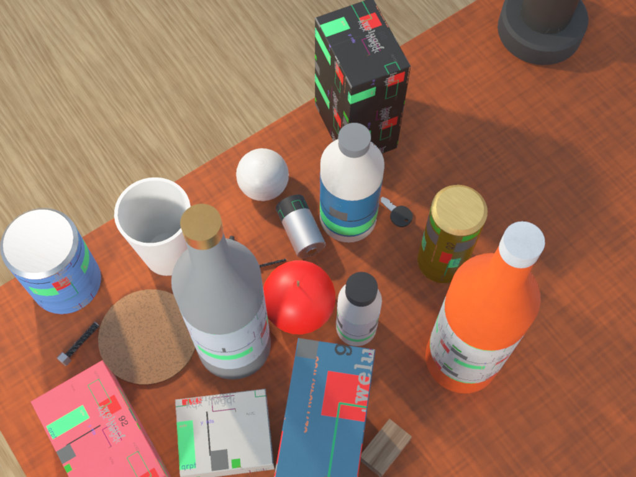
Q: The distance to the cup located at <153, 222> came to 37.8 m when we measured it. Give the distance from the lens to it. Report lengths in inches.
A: I think there's been a mix-up: it looks like 37.8 inches, not 37.8 m.
